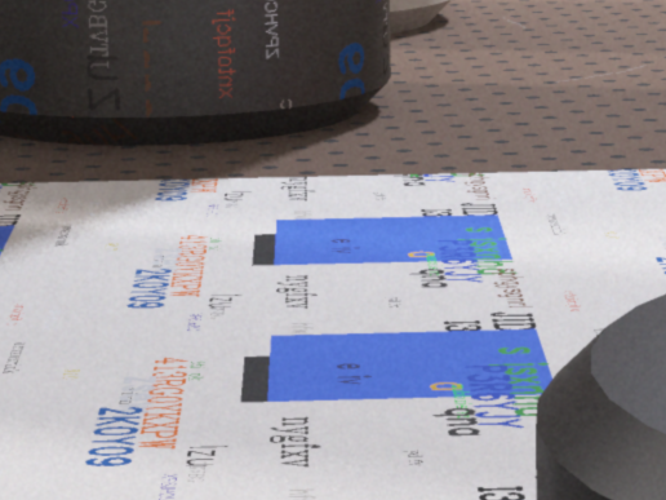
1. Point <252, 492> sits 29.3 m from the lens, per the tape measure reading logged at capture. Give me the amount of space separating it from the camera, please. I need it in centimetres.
Roughly 29.3 centimetres. The 29.3 m figure must have the wrong number or unit.
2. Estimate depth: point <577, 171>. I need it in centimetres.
46.5 centimetres
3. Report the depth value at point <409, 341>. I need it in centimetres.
35.5 centimetres
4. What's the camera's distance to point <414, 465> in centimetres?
30.1 centimetres
